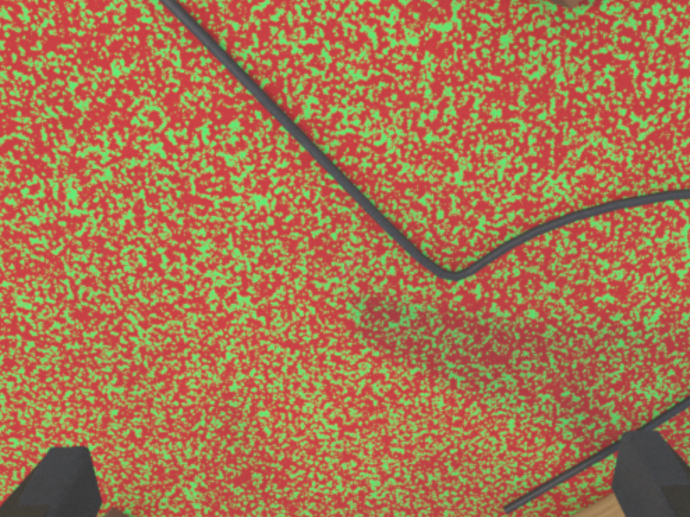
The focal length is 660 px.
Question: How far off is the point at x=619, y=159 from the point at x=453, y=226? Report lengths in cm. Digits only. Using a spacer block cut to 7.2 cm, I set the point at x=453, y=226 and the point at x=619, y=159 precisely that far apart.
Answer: 7.2

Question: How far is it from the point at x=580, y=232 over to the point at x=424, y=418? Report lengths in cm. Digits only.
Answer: 11.7

